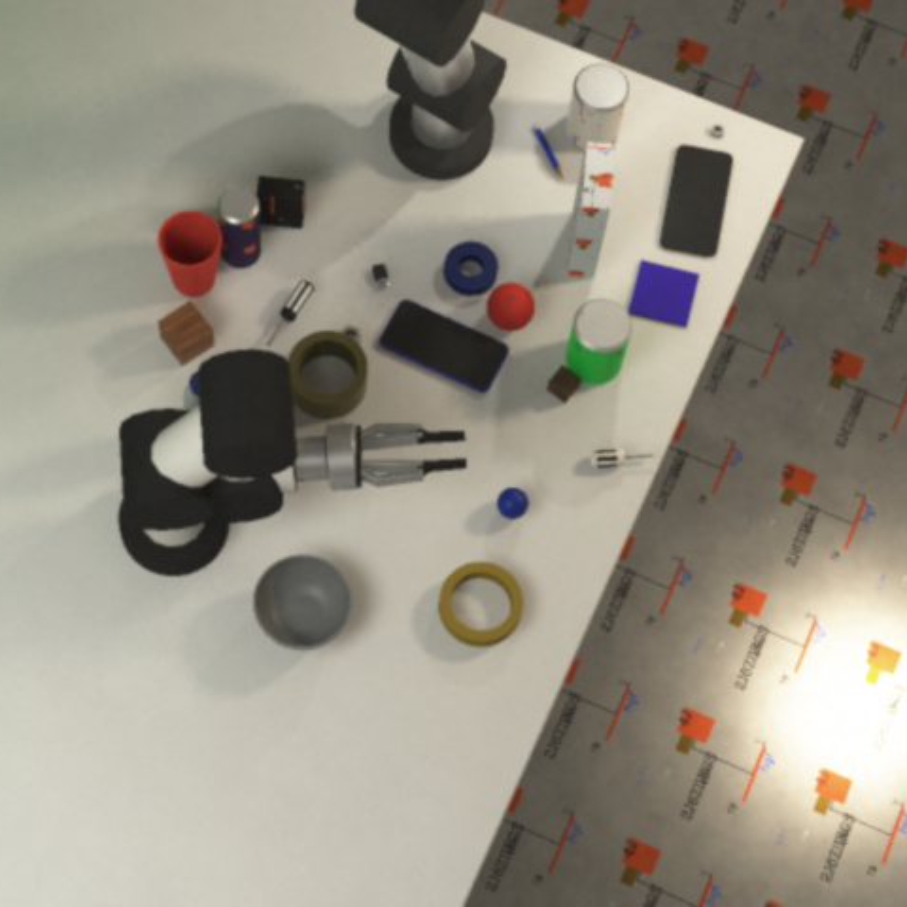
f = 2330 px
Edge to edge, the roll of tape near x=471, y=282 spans 0.2 ft.
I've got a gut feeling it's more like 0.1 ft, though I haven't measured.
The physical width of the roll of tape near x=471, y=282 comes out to 0.2 ft.
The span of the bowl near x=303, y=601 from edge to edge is 0.4 ft.
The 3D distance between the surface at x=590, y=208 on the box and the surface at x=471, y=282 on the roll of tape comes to 0.7 ft.
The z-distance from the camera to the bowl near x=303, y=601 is 9.5 ft.
